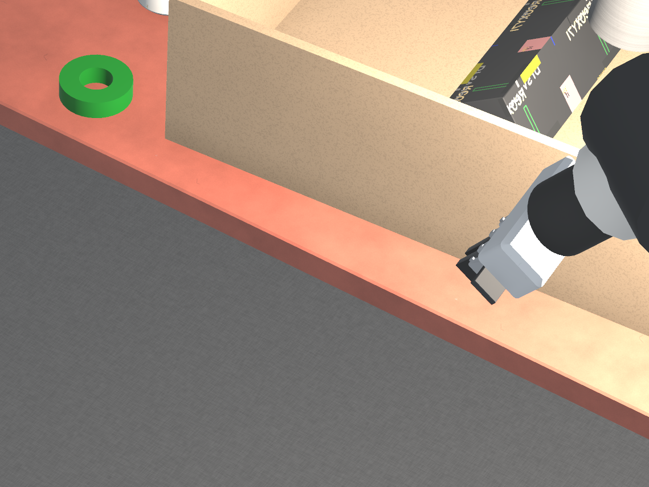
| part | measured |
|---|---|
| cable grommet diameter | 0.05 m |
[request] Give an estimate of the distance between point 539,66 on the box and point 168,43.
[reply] Straight line: 0.34 m.
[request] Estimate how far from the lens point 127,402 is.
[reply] It's about 3.68 m away.
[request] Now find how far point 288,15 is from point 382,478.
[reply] Looks like 0.7 m.
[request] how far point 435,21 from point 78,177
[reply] Around 0.93 m.
